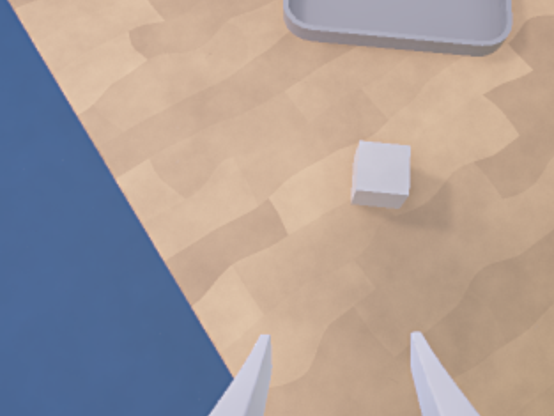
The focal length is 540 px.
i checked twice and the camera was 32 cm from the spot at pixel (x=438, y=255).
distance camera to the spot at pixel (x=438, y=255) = 32 cm
